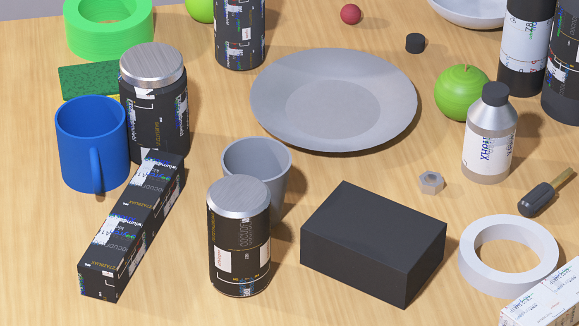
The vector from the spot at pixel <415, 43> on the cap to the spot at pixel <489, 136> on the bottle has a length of 0.9 feet.
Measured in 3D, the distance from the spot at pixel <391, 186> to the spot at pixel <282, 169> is 0.5 feet.
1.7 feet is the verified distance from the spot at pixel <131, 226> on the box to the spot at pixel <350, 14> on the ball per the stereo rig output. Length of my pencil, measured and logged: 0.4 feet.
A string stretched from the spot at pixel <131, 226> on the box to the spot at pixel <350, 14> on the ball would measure 1.7 feet.
